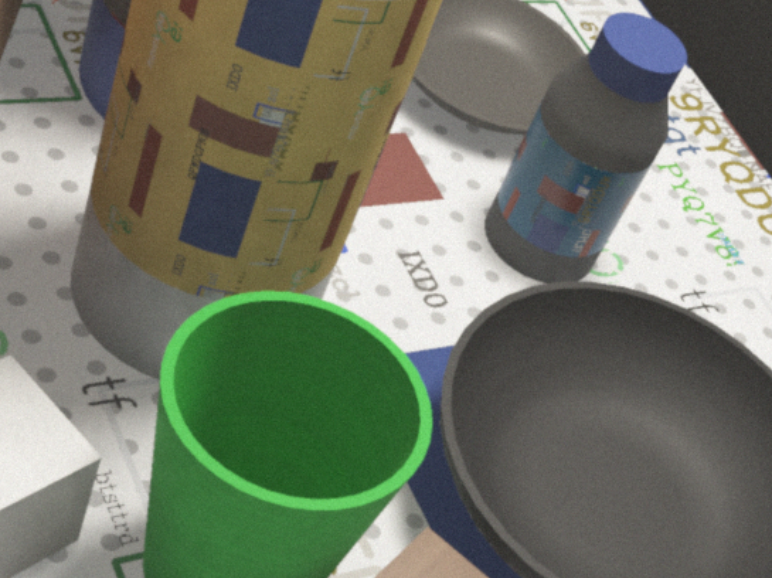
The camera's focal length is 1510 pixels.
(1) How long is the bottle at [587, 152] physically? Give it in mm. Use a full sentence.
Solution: The longest visible dimension of the bottle at [587, 152] is 101 millimetres.
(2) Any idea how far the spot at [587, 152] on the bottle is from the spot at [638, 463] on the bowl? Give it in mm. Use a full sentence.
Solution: As the crow flies, the spot at [587, 152] on the bottle to the spot at [638, 463] on the bowl is 105 millimetres.
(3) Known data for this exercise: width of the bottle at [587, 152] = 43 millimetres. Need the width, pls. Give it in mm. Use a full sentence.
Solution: The span of the bottle at [587, 152] from edge to edge is 43 millimetres.
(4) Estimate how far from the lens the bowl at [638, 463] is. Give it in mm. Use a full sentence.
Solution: Seen from the camera, the bowl at [638, 463] lies at a depth of 503 millimetres.
